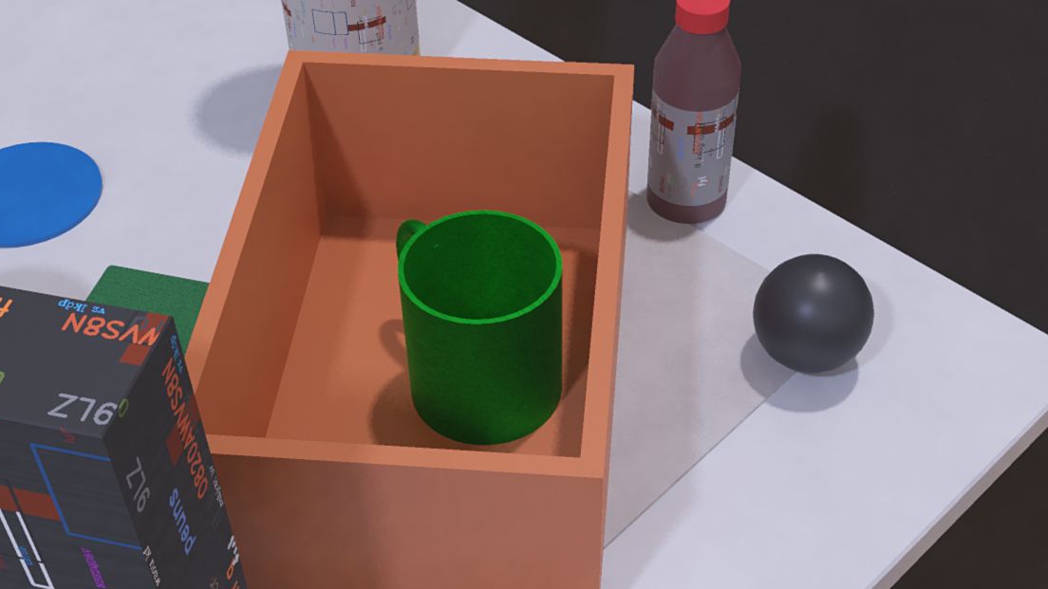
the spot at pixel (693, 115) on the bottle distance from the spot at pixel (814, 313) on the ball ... 150 mm
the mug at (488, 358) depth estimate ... 757 mm
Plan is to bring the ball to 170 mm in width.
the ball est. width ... 65 mm
